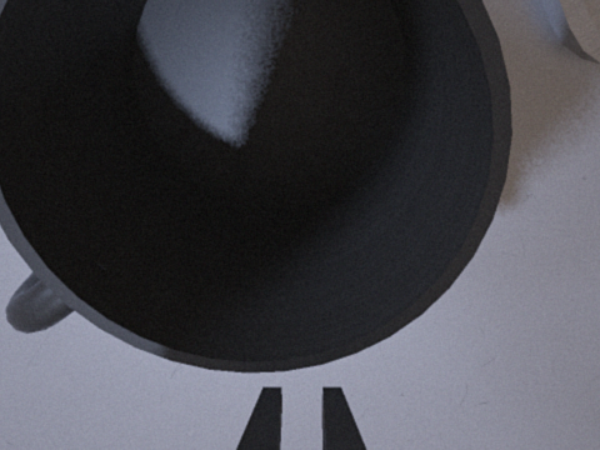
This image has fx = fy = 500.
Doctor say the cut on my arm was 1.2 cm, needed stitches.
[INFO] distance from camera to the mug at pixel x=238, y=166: 16 cm.
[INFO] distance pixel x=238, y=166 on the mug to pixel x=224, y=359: 8 cm.
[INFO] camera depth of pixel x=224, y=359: 10 cm.
